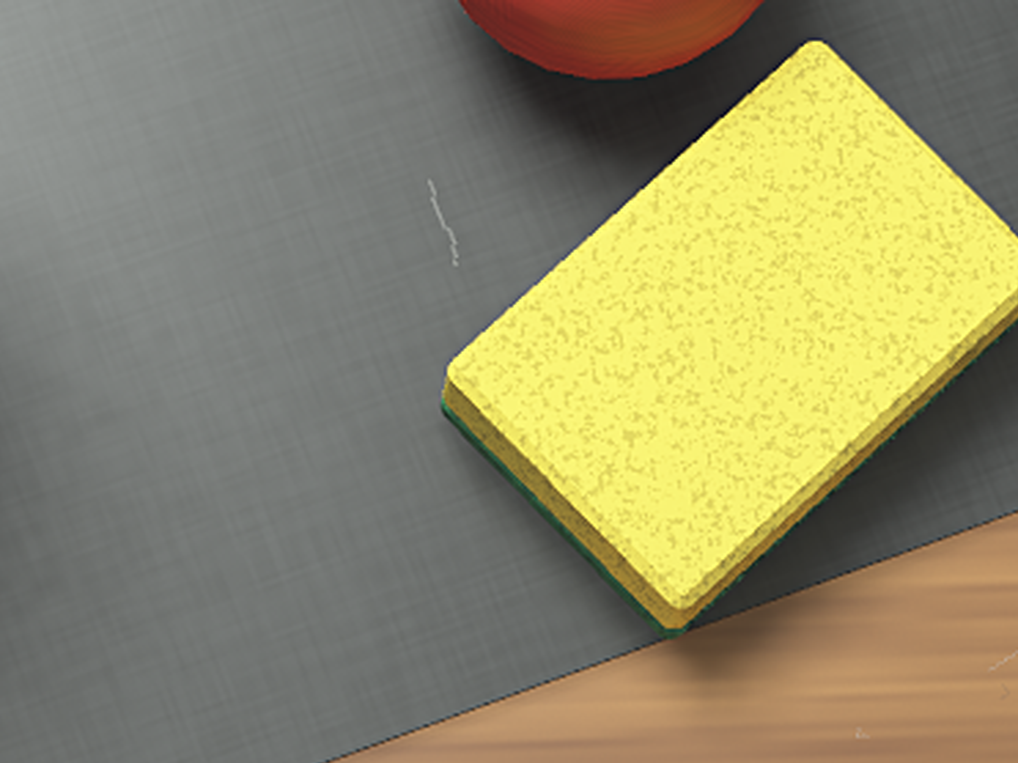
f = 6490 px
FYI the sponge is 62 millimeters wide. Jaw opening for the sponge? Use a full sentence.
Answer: In reality, the sponge is 62 millimeters wide.
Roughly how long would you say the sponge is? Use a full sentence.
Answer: The overall length of the sponge works out to 95 millimeters.
